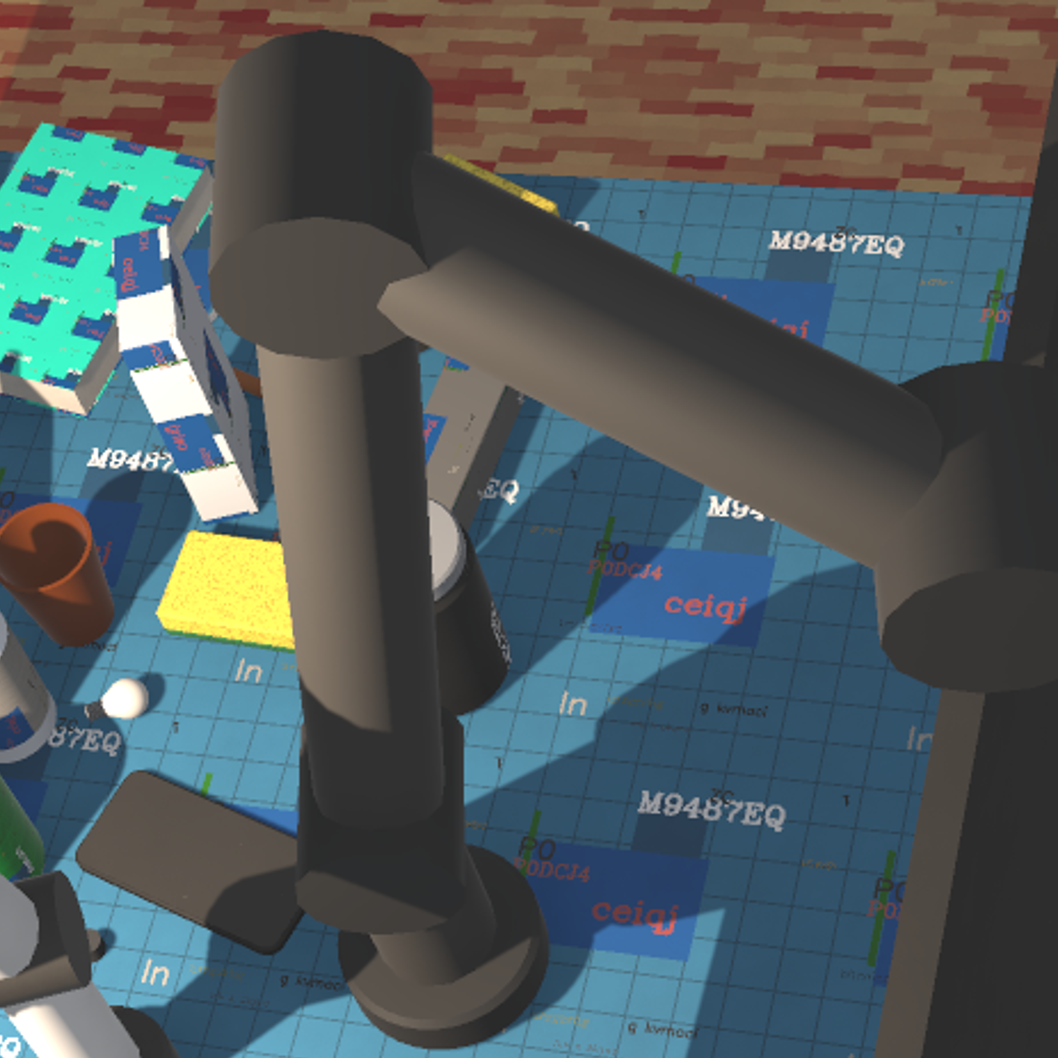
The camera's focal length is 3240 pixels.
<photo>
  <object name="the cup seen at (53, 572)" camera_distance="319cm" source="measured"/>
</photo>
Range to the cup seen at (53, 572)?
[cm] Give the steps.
Distance = 319.0 cm, as given
Answer: 319.0 cm
